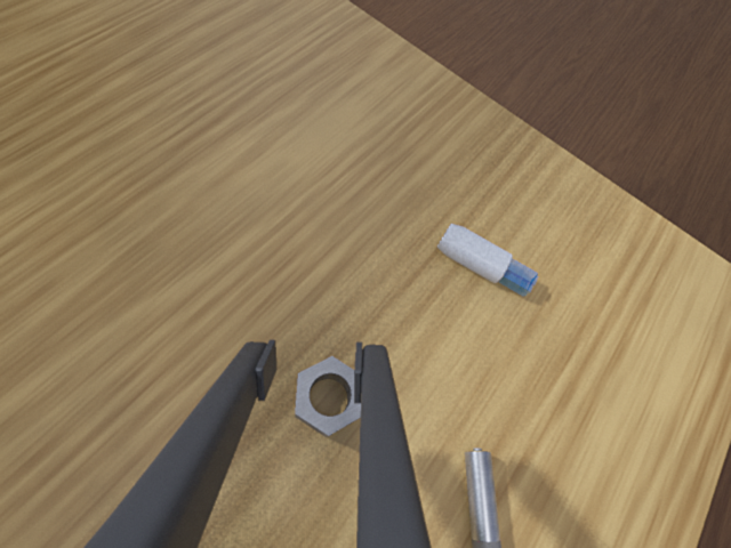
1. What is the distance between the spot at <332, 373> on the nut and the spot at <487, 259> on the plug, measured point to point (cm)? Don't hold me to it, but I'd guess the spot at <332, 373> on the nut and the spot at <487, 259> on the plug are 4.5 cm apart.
9 cm
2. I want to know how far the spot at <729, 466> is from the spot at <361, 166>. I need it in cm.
151.6 cm
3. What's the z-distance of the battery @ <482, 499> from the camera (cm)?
15.8 cm
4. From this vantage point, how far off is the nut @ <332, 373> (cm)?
16.7 cm
